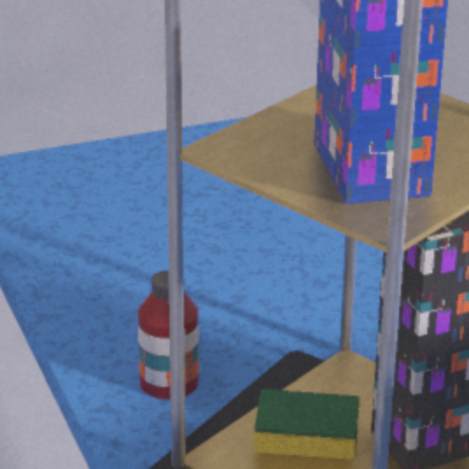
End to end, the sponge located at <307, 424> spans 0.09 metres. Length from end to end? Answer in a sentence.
The true length of the sponge located at <307, 424>, not its pixel size, is 0.09 metres.
